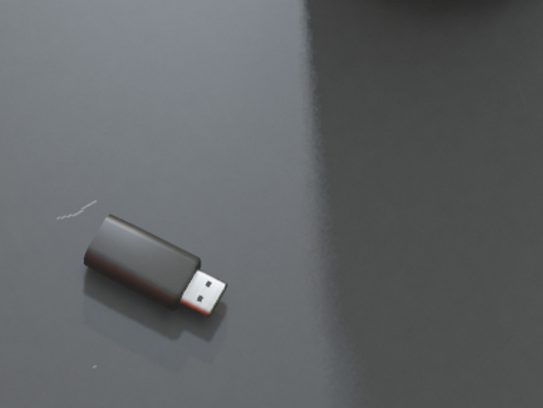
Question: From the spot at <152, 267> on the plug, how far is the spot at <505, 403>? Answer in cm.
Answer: about 7.6 centimetres

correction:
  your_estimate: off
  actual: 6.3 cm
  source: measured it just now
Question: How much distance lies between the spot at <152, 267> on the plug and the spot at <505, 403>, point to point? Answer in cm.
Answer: 6.3 centimetres

